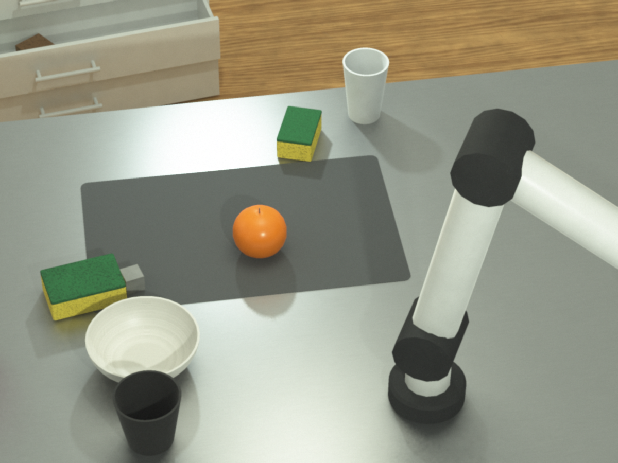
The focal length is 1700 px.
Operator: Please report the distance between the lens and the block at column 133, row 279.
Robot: 2.46 m
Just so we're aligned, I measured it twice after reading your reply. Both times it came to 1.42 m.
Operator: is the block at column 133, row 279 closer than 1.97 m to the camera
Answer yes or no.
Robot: yes
